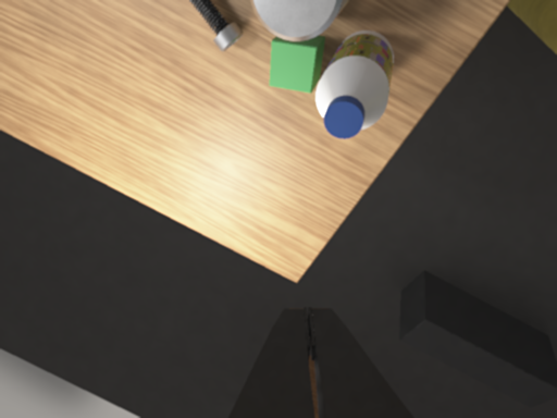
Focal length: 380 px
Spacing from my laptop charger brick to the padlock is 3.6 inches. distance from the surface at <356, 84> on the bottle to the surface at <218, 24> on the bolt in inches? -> roughly 7.5 inches
